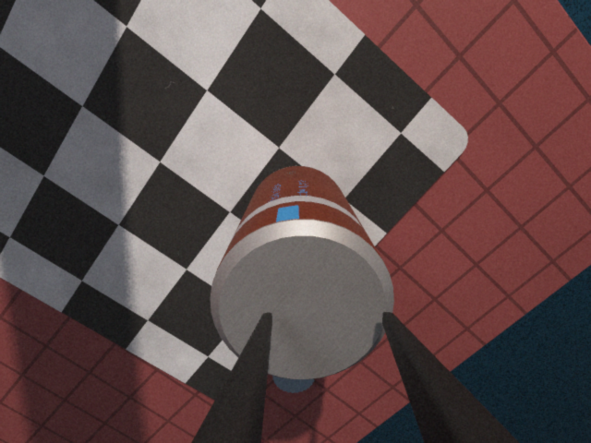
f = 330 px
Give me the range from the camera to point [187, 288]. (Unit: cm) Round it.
25cm.

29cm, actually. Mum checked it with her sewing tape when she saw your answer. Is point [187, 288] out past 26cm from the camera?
Yes.

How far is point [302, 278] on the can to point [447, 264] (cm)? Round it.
21cm.

